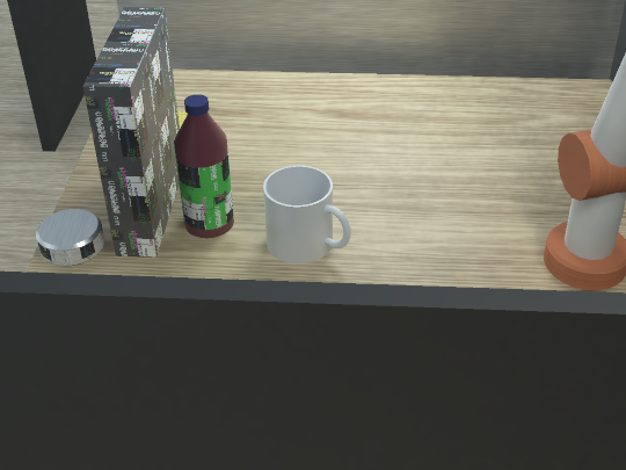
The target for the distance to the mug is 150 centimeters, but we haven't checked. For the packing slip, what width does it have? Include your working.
Distance ≈ 116.9 cm
Endpoints: (266, 216), (341, 212)
Apparent size = sqrt((341 - 266)^2 + (216 - 212)^2) = 75 px
Focal length ≈ 920 px
True size = distance * apparent size / focal length = 116.9 * 75 / 920 = 9.5 cm
